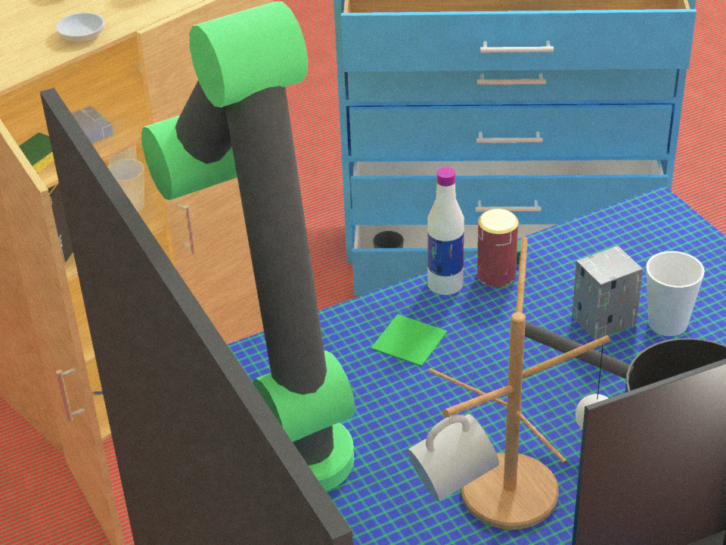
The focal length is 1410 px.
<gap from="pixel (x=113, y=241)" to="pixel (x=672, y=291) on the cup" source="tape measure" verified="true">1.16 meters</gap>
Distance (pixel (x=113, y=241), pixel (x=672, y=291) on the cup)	1.16 meters
